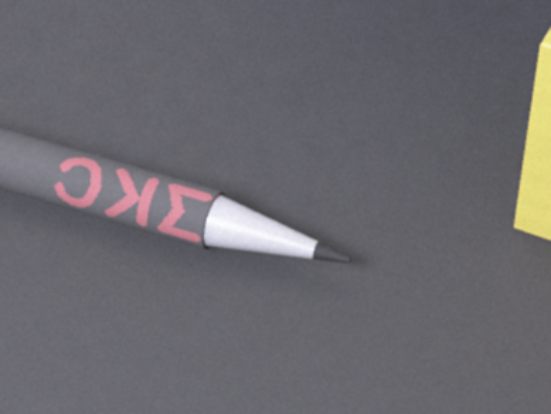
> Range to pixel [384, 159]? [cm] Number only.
30.1
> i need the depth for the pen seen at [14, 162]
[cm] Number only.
28.8
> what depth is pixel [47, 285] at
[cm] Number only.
28
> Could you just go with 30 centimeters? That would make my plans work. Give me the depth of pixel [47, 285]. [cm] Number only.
28
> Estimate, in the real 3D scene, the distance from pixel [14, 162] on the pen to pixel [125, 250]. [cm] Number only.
2.3
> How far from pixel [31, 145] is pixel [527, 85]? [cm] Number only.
8.9
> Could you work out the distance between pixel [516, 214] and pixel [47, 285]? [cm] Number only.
7.5
